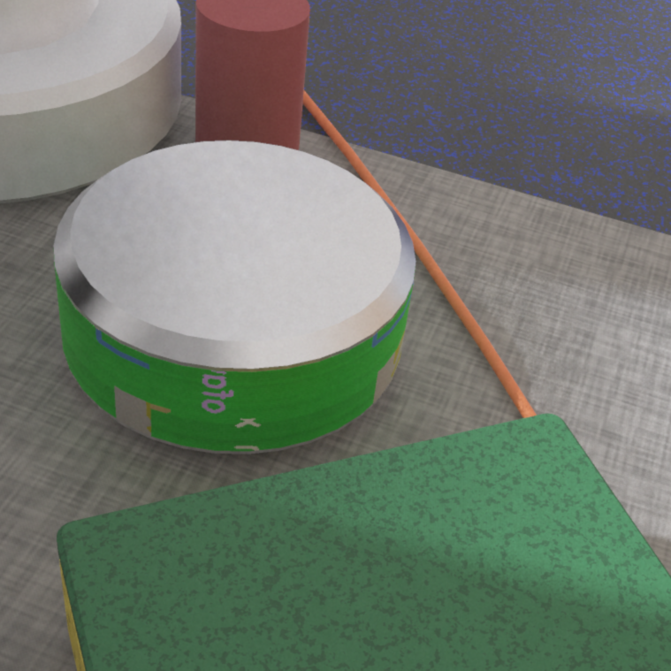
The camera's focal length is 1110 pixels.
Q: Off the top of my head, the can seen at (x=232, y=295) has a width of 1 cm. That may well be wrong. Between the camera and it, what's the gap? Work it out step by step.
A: True span ~ 7.9 cm
Opposite edges: (57, 297), (410, 297)
Span in the image = 410 - 57 = 353 px
Depth = focal length * true span / span in the image = 1110 * 7.9 / 353 = 24.8 cm
